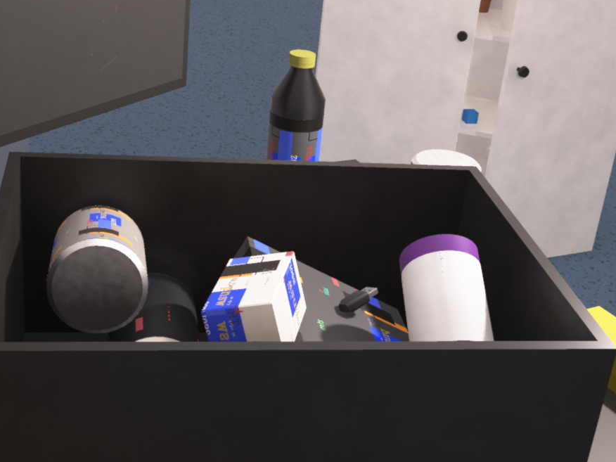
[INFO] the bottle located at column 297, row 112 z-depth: 1188 millimeters
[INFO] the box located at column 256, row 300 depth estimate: 666 millimeters
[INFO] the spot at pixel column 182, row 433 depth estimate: 635 millimeters
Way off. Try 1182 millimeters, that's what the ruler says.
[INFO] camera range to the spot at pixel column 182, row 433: 1182 millimeters
